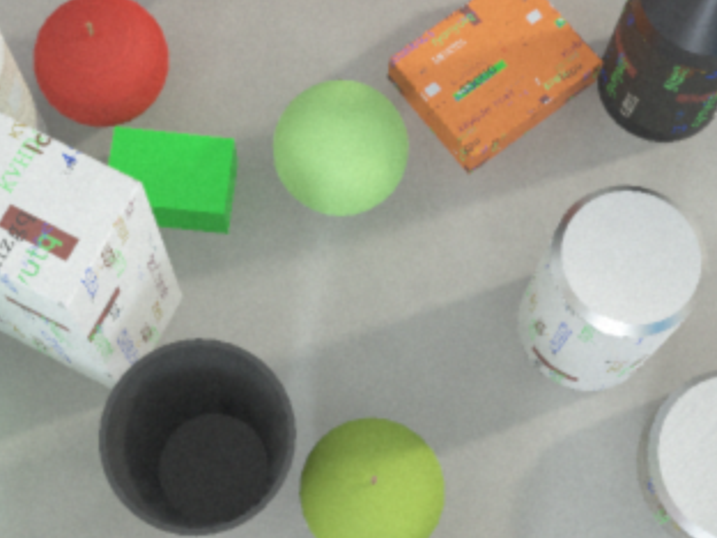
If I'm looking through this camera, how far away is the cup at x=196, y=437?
71.7 centimetres

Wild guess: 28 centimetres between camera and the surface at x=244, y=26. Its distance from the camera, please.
78.1 centimetres

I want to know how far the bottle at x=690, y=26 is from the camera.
65.5 centimetres

